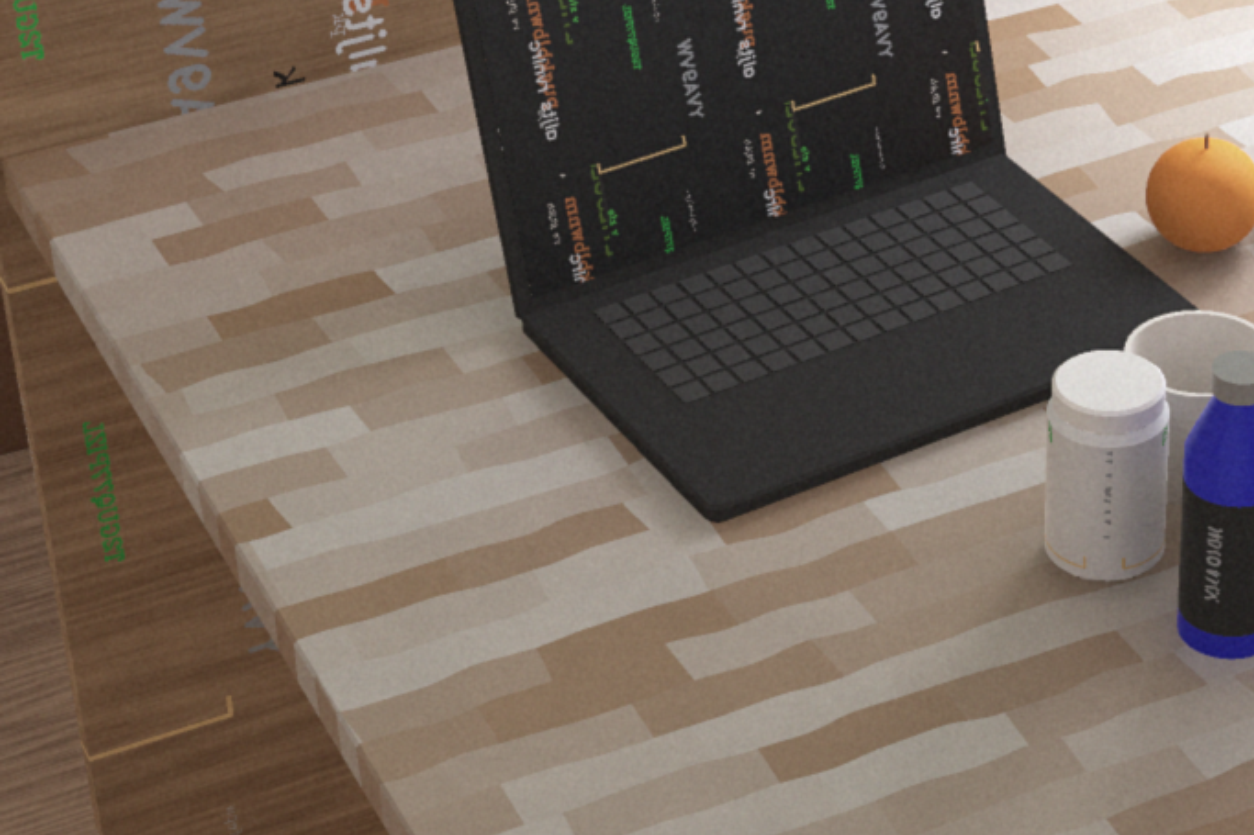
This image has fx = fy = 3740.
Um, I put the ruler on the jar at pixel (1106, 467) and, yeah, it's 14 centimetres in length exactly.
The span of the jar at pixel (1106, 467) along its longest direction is 14 centimetres.
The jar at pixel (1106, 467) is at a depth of 221 centimetres.
